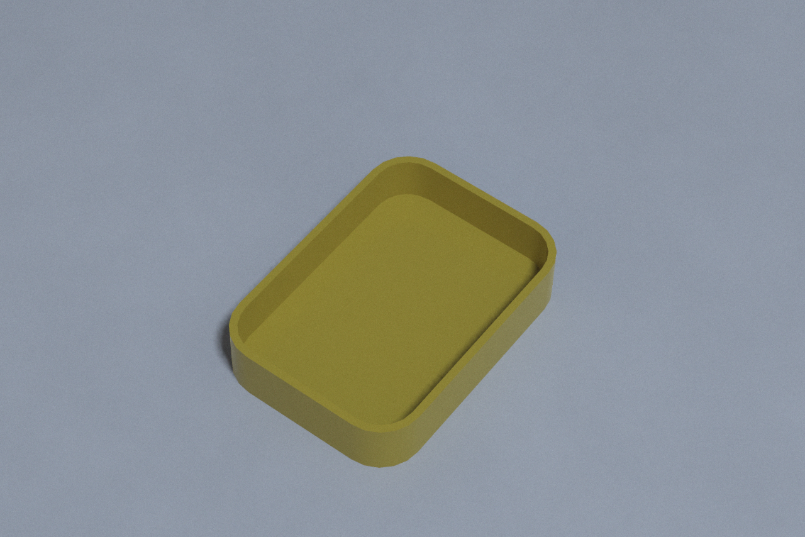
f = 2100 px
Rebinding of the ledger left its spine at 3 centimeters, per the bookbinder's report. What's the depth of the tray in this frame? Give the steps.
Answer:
Real size ~ 9.2 cm
Opposite edges: (291, 419), (490, 195)
Size in the image = sqrt((490 - 291)**2 + (419 - 195)**2) = 300 px
Depth = focal length * real size / size in the image = 2100 * 9.2 / 300 = 64.4 cm
